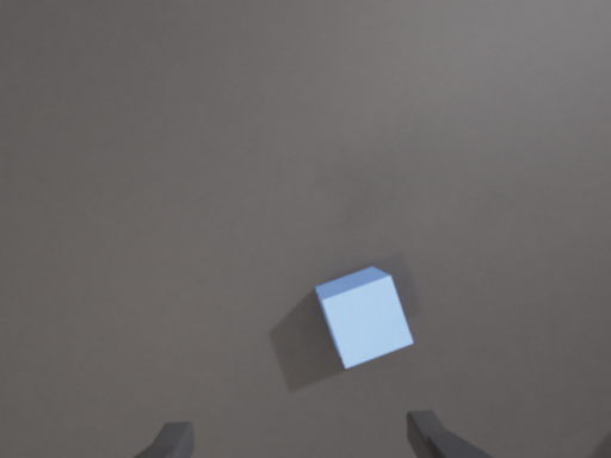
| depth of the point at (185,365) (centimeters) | 27 |
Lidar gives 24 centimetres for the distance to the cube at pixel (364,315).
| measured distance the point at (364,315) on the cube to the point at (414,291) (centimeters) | 7 |
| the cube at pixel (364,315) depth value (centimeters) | 24 |
